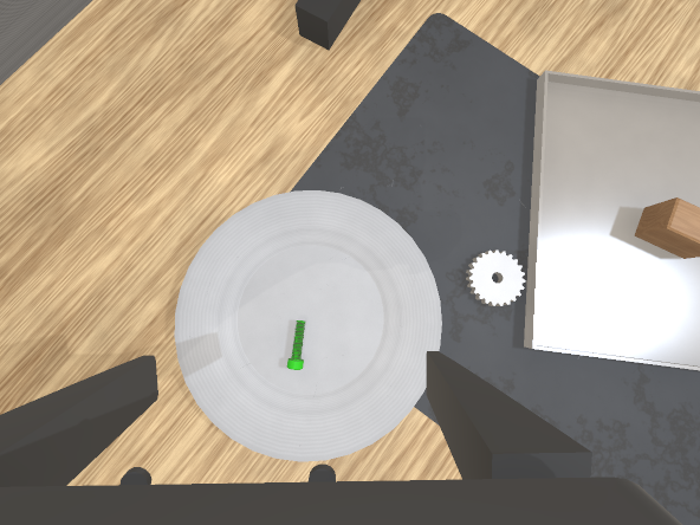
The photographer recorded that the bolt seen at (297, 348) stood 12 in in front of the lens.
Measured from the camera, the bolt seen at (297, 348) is 12 in away.
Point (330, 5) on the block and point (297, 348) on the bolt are 14 in apart.
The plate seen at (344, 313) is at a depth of 13 in.
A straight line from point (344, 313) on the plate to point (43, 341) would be 12 in long.
